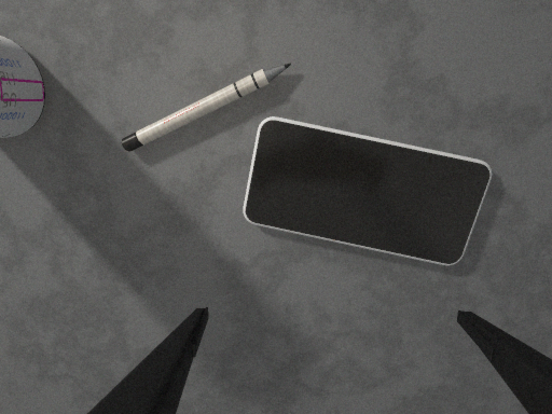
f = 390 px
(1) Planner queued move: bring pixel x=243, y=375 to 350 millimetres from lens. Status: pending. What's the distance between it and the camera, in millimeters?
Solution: 312 millimetres.
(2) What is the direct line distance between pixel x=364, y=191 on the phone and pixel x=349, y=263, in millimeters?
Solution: 57 millimetres.
